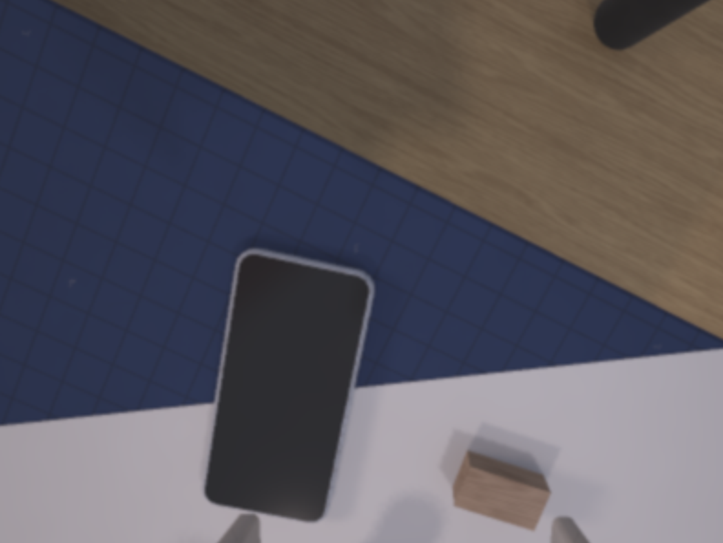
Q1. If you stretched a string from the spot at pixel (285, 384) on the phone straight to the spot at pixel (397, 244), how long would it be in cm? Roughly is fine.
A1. 10 centimetres

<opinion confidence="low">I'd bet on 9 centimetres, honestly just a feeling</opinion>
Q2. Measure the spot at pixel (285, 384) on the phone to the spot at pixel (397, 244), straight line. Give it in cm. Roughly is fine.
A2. 10 centimetres

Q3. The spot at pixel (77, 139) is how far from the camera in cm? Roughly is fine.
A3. 29 centimetres

